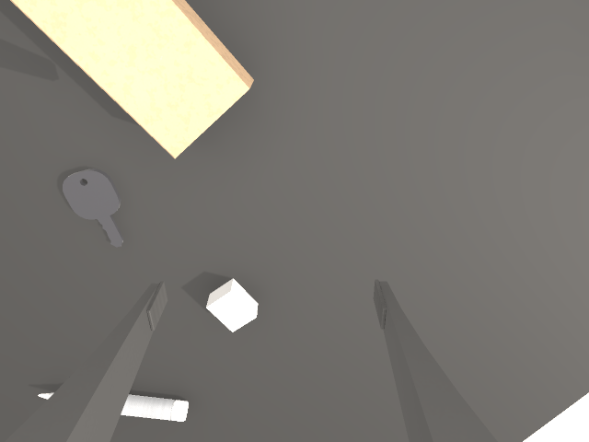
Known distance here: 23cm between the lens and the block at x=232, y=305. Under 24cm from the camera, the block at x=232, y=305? Yes.
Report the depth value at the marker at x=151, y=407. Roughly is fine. About 27cm.
